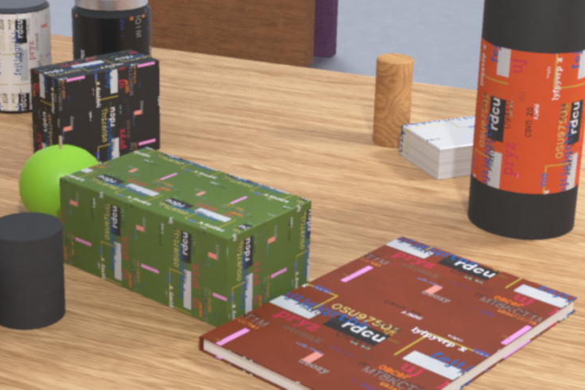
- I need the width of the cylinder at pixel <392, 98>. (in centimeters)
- approximately 3.4 centimetres
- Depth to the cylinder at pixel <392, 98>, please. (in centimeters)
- approximately 118.5 centimetres
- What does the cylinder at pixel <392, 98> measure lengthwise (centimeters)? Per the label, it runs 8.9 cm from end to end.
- 8.9 centimetres
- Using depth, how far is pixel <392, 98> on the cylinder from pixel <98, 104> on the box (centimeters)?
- approximately 27.6 centimetres
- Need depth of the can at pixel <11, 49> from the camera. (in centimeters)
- approximately 123.9 centimetres
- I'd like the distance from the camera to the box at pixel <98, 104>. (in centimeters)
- approximately 111.4 centimetres
